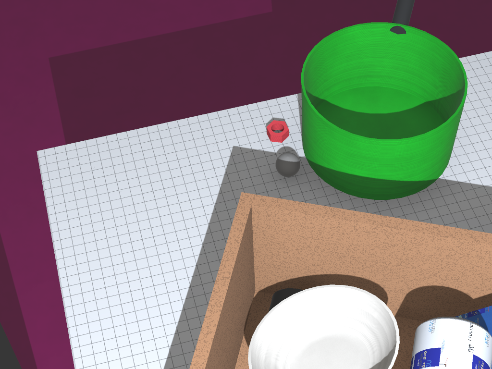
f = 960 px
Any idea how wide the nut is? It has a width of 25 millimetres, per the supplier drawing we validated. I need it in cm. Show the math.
Actual size = 2.5 cm (your figure)
So the width is 2.5 cm.
